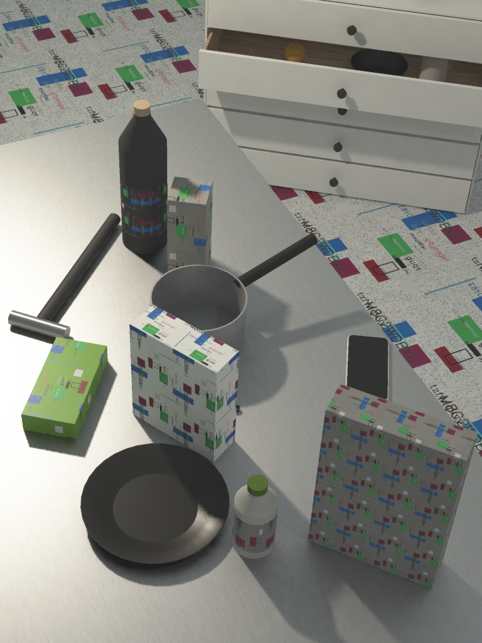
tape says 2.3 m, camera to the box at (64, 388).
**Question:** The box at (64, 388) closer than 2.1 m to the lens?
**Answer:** no

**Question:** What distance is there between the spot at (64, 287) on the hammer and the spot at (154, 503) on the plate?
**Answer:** about 0.6 m

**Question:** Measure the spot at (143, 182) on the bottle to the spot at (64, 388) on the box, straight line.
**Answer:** about 0.5 m

